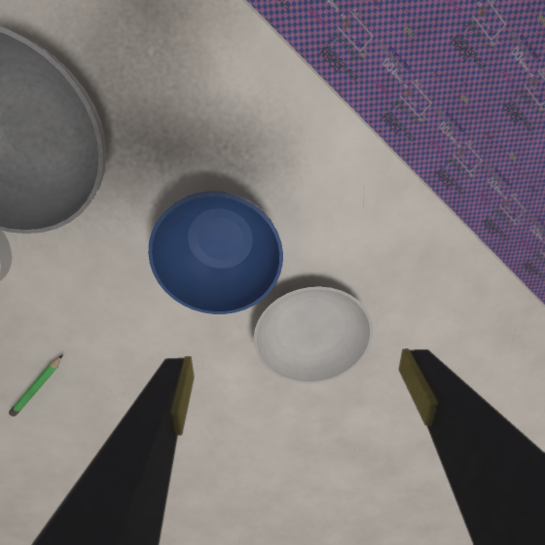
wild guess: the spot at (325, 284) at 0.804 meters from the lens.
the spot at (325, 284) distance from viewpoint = 0.373 meters
